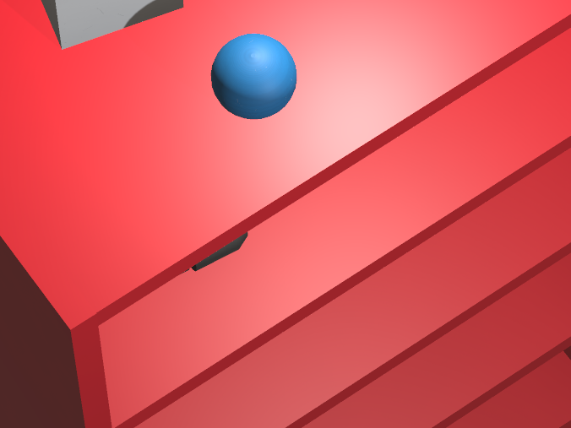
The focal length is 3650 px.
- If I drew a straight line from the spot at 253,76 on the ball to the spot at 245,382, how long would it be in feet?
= 1
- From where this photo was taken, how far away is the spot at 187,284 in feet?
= 5.9
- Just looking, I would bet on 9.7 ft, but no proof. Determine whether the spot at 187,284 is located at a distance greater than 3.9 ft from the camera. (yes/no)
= Yes.
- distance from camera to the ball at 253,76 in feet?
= 5.5
